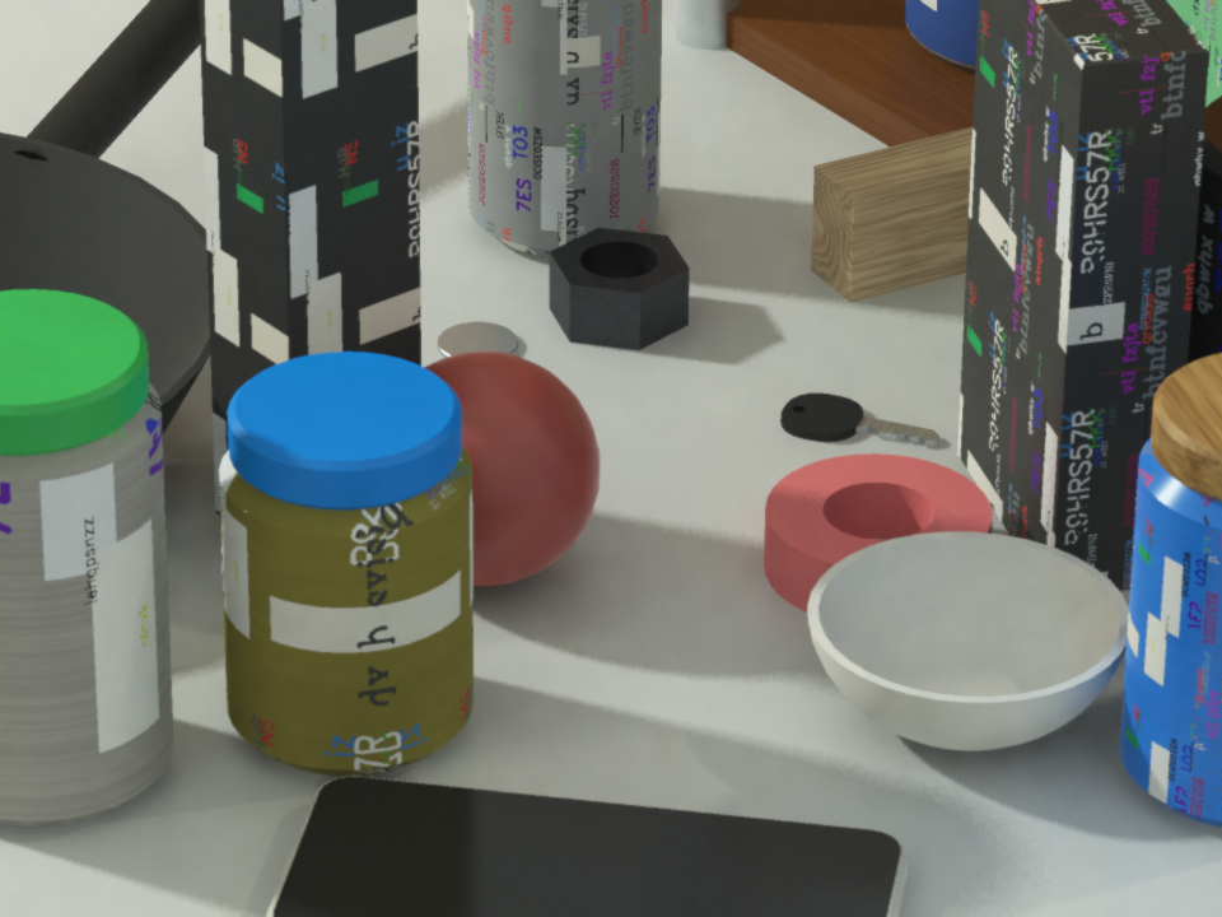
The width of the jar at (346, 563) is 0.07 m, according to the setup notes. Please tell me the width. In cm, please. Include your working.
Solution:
Real size: about 7.0 cm (as stated)
Answer: 7.0 cm
